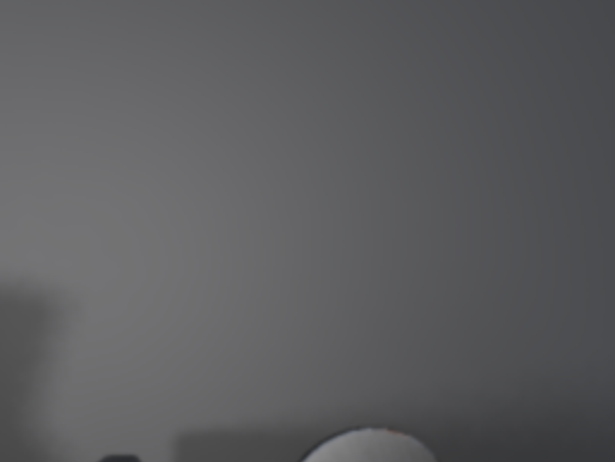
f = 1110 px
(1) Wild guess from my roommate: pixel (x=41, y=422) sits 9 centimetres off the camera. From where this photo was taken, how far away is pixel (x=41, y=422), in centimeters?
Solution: 12
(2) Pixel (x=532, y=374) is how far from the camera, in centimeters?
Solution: 14
